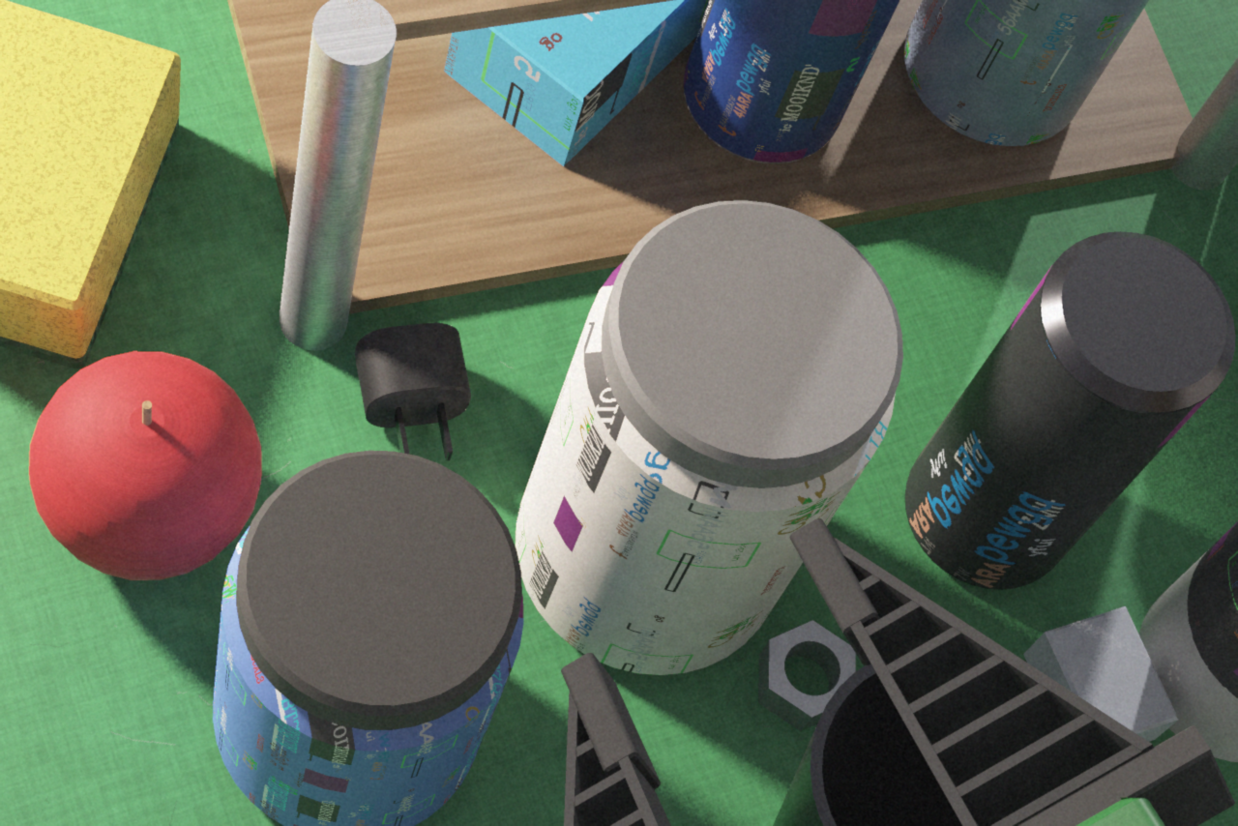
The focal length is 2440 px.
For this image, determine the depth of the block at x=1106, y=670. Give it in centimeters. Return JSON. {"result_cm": 71.1}
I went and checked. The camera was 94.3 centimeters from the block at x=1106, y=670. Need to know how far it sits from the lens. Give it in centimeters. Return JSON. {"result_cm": 94.3}
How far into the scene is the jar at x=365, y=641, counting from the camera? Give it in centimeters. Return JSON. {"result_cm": 77.3}
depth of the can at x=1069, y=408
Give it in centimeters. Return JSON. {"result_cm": 84.1}
